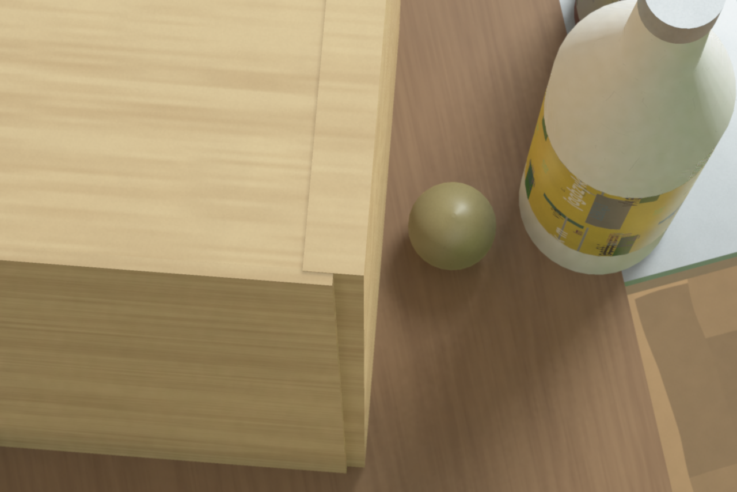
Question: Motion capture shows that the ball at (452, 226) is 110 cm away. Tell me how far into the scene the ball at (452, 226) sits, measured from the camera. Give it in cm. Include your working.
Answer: Depth ≈ 110.0 cm (given)
So the depth is 110.0 cm.
